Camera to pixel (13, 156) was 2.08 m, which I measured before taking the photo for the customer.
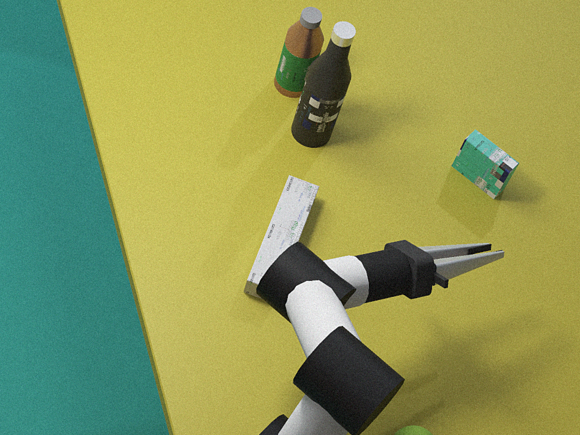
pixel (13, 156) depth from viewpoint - 2.08 m.
